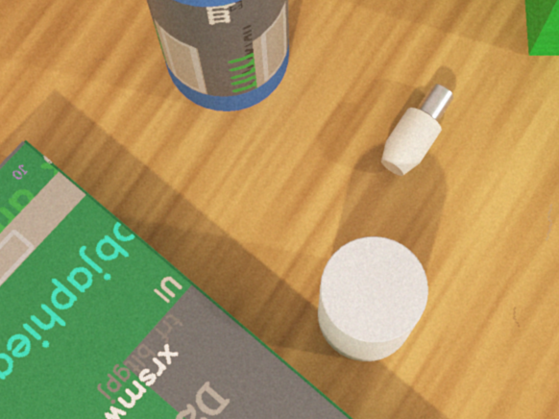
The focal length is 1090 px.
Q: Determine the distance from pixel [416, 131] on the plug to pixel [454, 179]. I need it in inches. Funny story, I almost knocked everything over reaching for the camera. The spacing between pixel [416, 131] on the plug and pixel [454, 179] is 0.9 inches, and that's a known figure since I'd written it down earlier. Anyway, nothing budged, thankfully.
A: 0.9
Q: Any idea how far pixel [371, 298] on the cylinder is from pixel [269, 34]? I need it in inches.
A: 3.3
